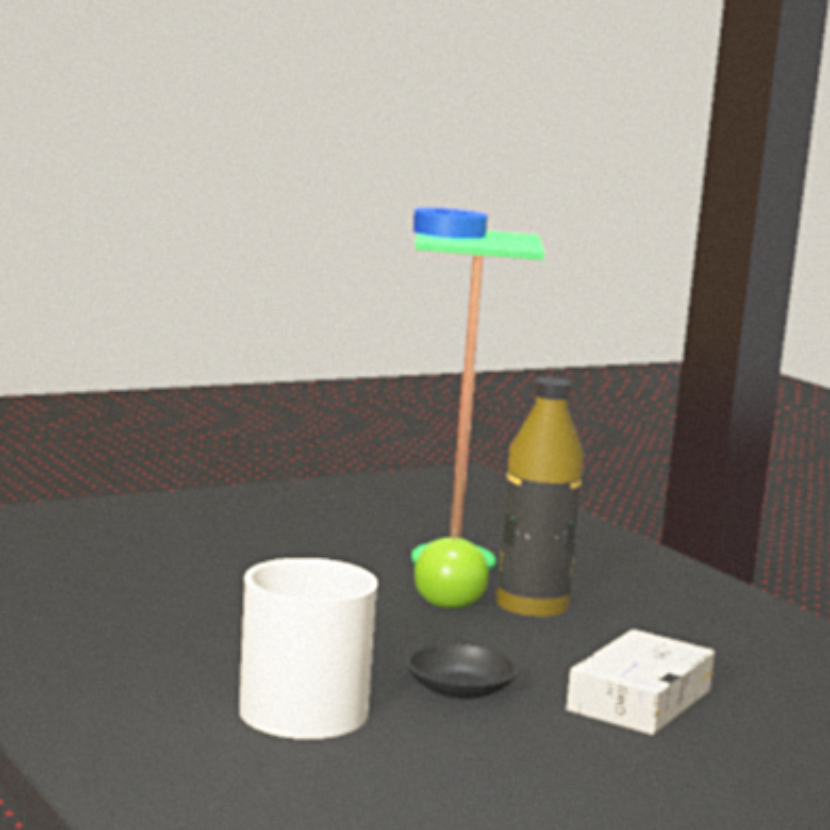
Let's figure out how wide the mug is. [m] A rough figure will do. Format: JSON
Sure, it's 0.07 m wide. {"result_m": 0.07}
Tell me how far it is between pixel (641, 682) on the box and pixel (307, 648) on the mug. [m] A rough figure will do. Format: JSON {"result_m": 0.2}
